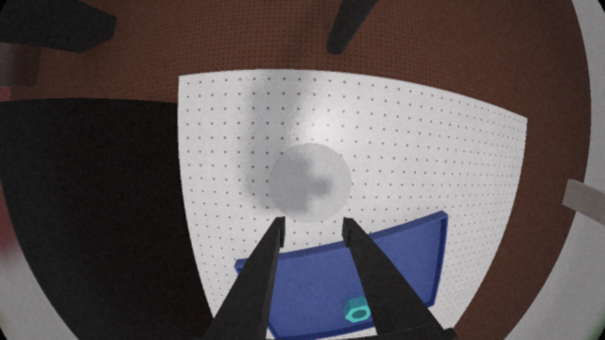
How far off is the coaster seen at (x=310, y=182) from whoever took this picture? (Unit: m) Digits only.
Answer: 0.231
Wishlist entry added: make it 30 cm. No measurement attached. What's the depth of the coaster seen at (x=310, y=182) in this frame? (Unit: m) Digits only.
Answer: 0.231
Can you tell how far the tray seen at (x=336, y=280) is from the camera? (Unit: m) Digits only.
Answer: 0.266
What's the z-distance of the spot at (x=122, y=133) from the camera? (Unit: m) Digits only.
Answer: 0.371
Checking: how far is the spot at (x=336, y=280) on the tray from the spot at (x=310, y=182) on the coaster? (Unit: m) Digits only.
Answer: 0.149
